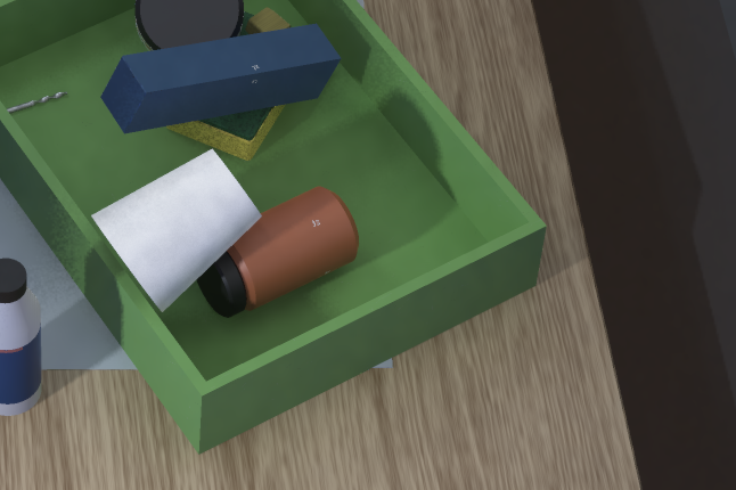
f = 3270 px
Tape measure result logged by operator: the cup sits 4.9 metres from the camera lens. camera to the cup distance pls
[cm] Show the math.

Distance from the camera ≈ 490.0 cm, as given
No estimate is needed, so the answer is 490.0 cm.
